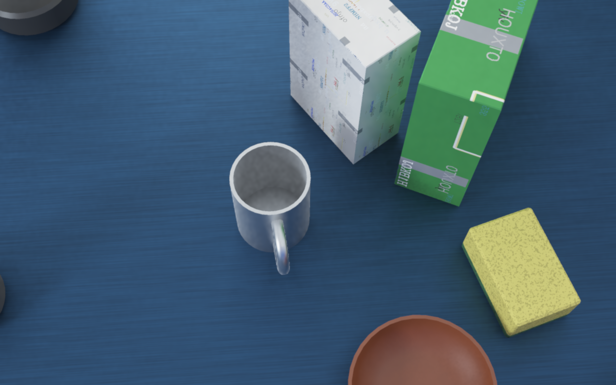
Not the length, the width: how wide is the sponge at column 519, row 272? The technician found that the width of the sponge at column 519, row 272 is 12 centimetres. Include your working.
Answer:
Real span ≈ 12.0 cm (from the question)
Answer: 12.0 cm
